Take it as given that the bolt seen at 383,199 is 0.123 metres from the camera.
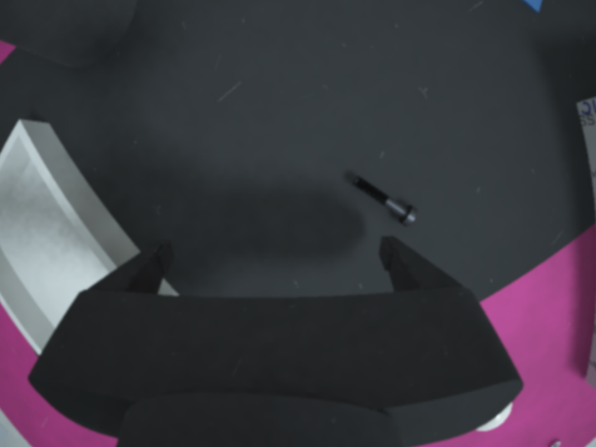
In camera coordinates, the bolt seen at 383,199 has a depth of 0.123 metres.
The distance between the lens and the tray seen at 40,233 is 0.133 metres.
